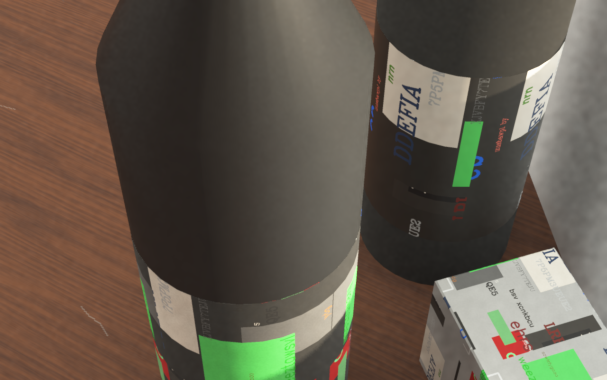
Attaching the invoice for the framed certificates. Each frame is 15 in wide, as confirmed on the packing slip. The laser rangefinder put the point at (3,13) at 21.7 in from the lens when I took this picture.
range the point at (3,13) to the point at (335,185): 14.7 in
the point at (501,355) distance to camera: 13.1 in
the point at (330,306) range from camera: 11.3 in
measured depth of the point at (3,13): 21.7 in
